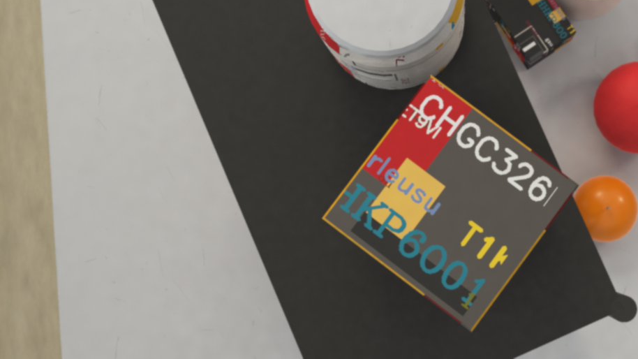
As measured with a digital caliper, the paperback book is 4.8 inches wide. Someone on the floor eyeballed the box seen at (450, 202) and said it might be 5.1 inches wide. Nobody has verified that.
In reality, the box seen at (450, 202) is 2.9 inches wide.
